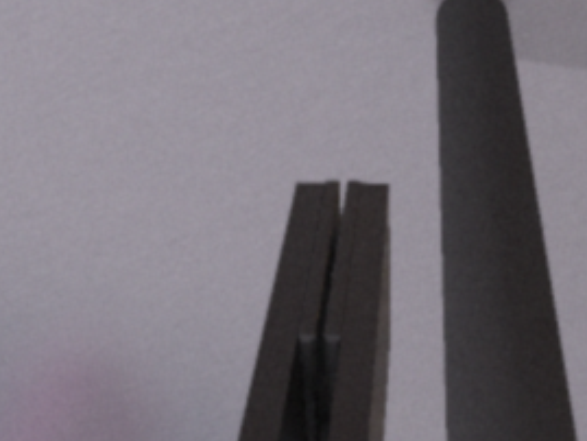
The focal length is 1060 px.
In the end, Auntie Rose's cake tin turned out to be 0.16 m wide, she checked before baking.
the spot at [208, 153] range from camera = 1.43 m
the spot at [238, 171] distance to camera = 1.44 m
